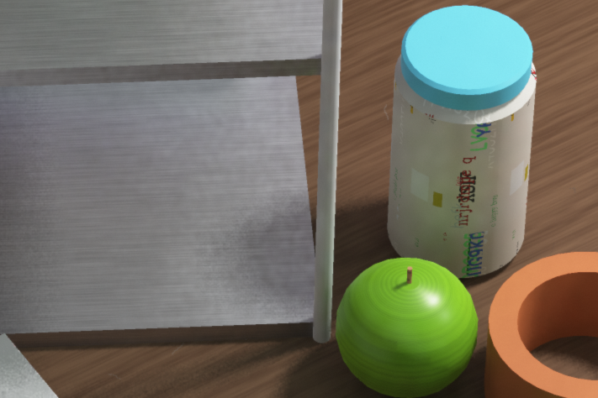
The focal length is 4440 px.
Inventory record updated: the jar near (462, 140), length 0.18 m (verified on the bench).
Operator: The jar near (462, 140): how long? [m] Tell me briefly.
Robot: 0.18 m end to end.
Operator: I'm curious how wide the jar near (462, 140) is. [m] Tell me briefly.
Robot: 0.09 m wide.
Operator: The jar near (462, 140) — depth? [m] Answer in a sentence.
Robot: It's 2.82 m away.
